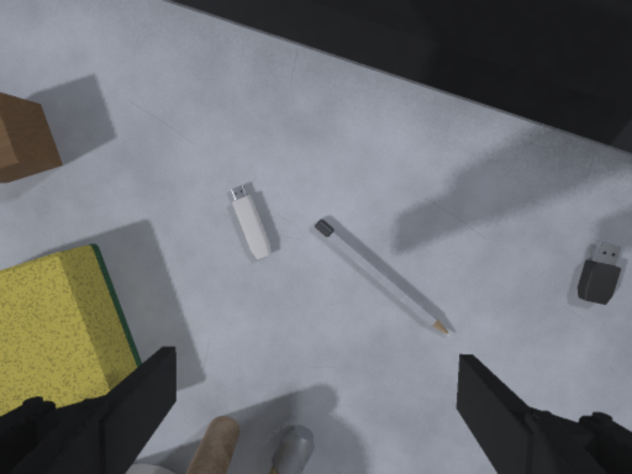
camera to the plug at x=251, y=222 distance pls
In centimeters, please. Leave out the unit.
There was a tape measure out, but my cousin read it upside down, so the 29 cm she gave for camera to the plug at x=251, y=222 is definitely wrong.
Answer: 24.6
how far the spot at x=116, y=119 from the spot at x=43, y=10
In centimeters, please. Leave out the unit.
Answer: 7.2
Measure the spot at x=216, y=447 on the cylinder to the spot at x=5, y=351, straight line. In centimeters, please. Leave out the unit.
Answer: 12.5
